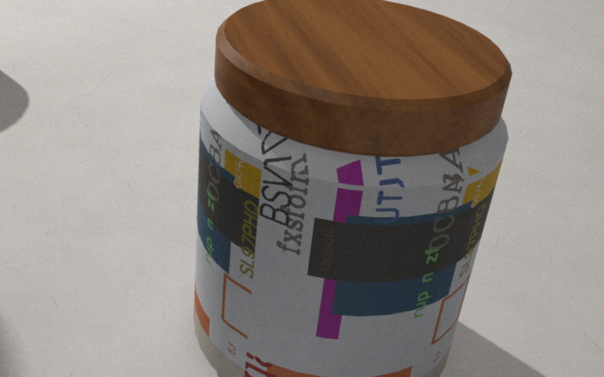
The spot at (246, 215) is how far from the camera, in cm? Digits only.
18.7
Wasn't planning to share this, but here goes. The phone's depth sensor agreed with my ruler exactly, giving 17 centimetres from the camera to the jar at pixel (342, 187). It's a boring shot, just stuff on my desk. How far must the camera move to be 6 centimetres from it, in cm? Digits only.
11
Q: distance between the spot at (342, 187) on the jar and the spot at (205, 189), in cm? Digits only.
4.7
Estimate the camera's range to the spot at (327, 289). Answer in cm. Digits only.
18.6
